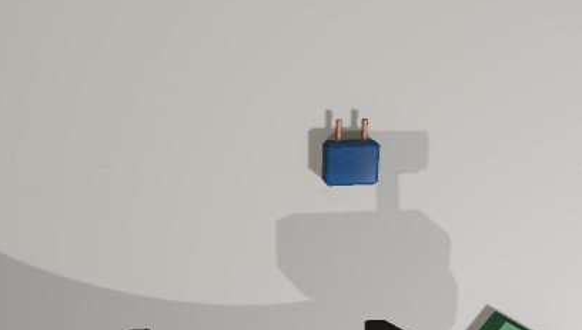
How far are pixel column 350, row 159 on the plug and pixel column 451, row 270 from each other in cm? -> 14.1 cm
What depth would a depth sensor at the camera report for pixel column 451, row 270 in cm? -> 40.4 cm
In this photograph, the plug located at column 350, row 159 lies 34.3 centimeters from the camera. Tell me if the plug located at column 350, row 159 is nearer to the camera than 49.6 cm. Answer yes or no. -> yes
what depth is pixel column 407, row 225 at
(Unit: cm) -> 38 cm
